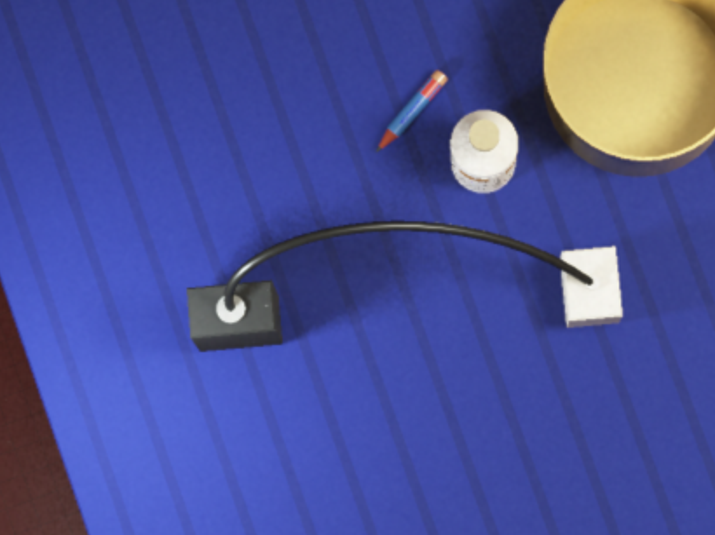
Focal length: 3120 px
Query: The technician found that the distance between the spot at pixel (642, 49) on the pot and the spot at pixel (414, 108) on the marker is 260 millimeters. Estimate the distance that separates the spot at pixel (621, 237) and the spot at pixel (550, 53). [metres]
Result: 0.22 m.
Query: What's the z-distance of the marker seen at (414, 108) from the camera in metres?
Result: 3.4 m.
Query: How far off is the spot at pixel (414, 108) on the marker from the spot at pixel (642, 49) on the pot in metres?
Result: 0.26 m.
